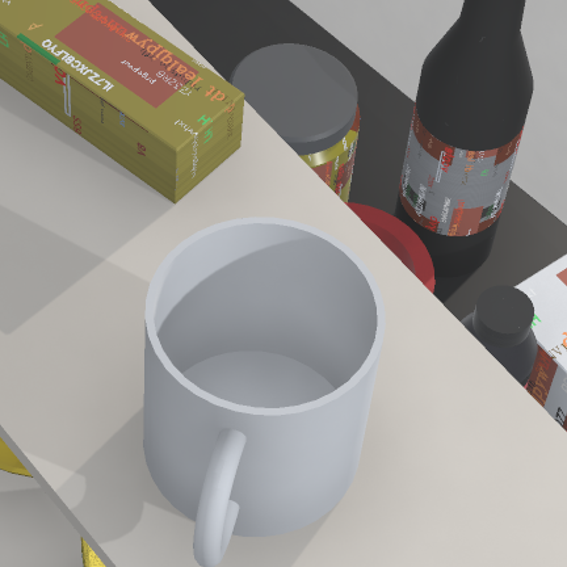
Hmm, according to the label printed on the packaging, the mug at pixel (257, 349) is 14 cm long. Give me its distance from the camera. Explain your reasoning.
Physical span ~ 14.0 cm (your figure)
Edge pixels: (262, 535), (266, 218)
Span in pixels = sqrt((266 - 262)**2 + (535 - 218)**2) = 317 px
Focal length ~ 1950 px
Distance = focal length * physical span / span in pixels = 1950 * 14.0 / 317 = 86.1 cm
